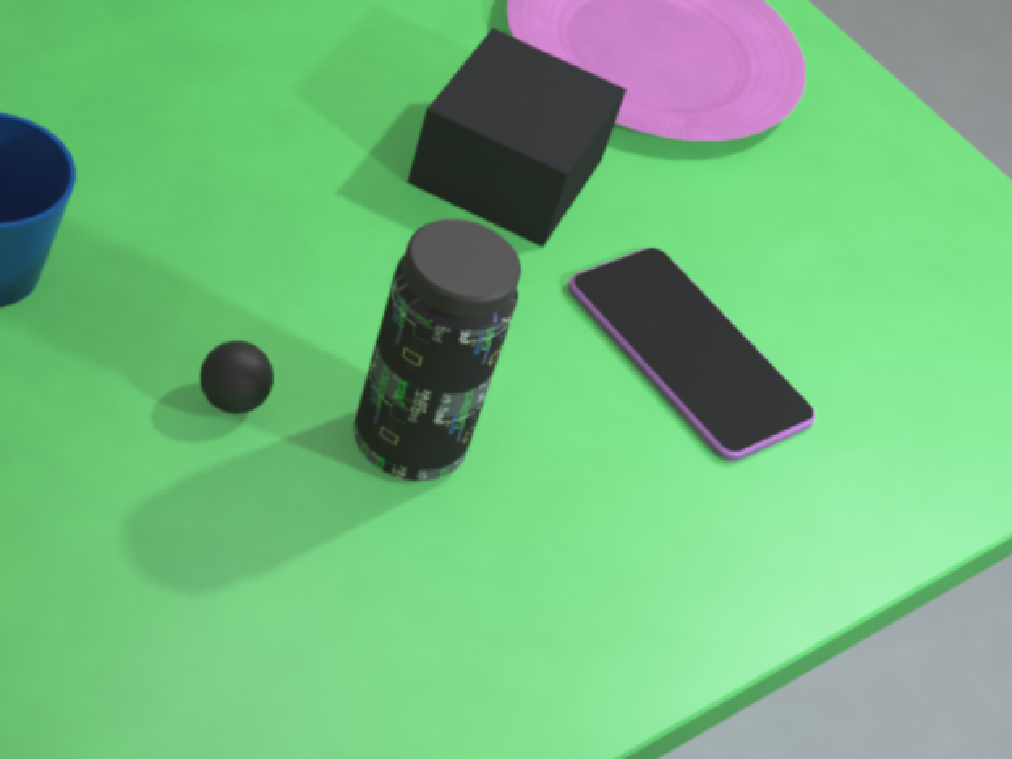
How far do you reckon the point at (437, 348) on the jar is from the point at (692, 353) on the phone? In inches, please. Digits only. 9.3
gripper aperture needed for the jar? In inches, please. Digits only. 2.4
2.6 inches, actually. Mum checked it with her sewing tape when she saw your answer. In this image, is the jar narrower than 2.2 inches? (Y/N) N.
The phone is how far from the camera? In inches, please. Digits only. 52.5
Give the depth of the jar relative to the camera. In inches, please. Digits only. 44.7
